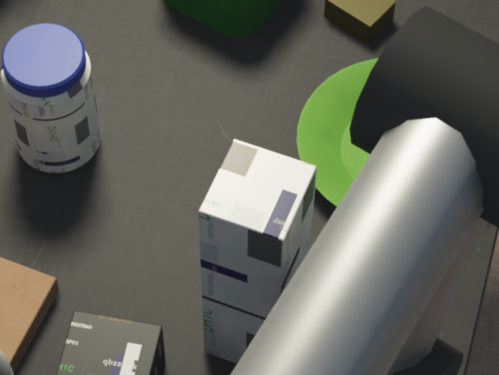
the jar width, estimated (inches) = 2.8
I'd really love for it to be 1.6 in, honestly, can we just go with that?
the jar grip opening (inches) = 2.8
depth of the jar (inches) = 44.7
